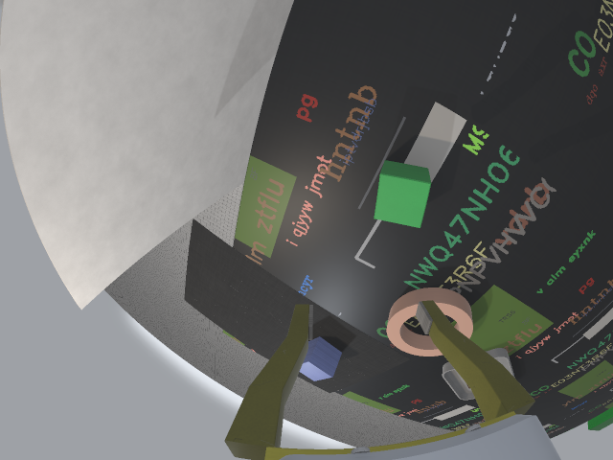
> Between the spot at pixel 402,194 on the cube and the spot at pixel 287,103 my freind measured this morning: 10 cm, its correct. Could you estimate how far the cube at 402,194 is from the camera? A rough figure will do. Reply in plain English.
The z-distance from the camera to the cube at 402,194 is 14 cm.
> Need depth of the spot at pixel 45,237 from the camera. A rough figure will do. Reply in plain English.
The z-distance from the camera to the spot at pixel 45,237 is 21 cm.
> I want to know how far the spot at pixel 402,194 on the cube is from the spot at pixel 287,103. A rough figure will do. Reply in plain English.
The vector from the spot at pixel 402,194 on the cube to the spot at pixel 287,103 has a length of 10 cm.
